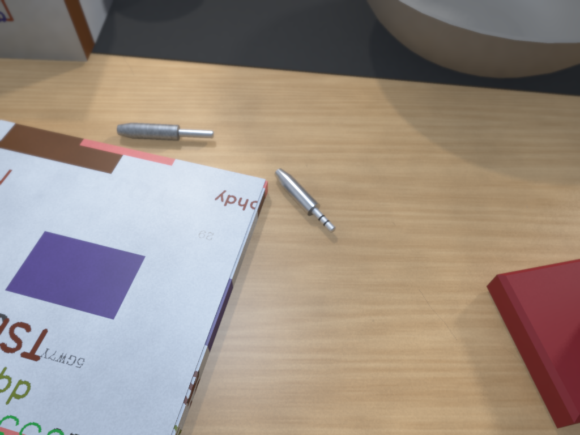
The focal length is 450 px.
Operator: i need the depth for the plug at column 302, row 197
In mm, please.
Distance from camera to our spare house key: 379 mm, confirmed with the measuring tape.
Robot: 209 mm
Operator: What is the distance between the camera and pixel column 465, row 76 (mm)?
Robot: 272 mm
